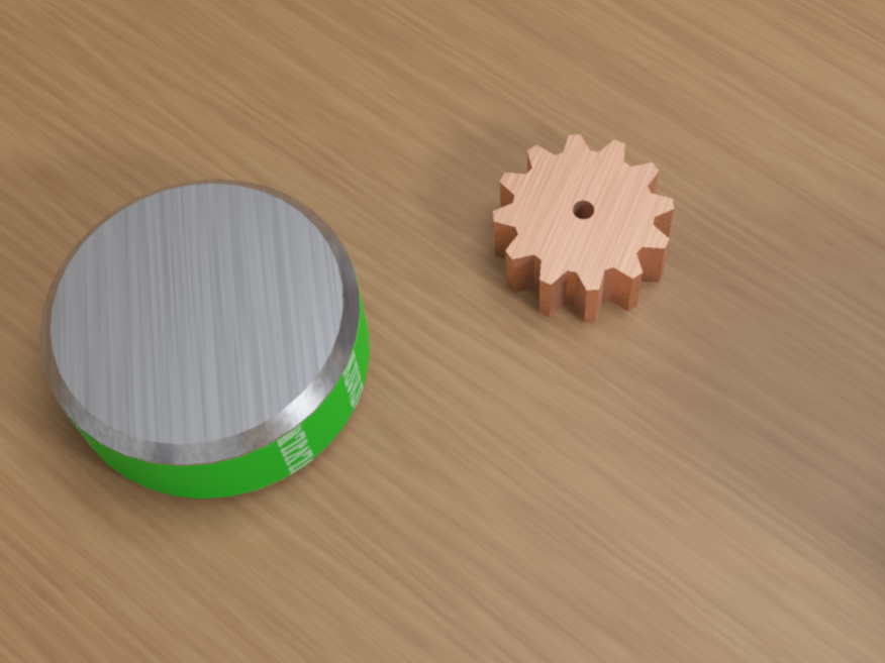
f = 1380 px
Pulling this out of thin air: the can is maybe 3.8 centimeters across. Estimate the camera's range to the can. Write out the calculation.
Physical size ≈ 8.3 cm
Edge pixels: (46, 377), (361, 303)
Size in the image = √((361 - 46)² + (377 - 303)²) = 324 px
Distance from the camera = focal length · physical size / size in the image = 1380 · 8.3 / 324 = 35.4 cm
